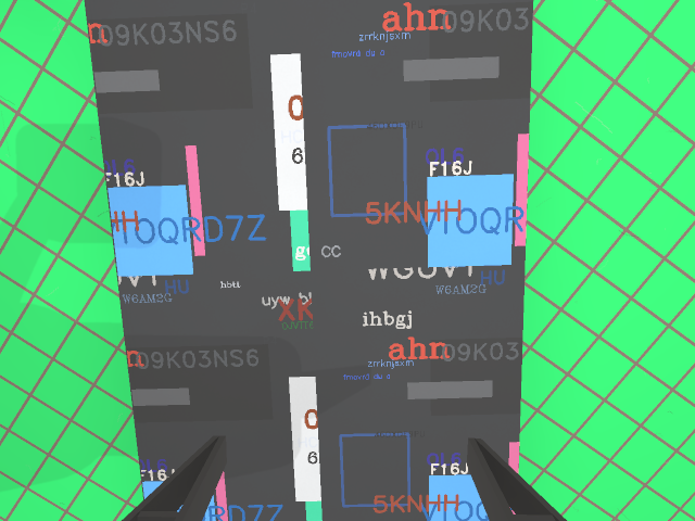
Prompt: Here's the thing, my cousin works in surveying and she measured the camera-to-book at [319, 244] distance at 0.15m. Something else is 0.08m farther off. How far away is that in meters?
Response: That comes to 0.23m.

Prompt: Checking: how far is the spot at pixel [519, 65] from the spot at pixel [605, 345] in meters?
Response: Straight line: 0.104m.

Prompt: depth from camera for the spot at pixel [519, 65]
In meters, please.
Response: 0.14m from the camera.

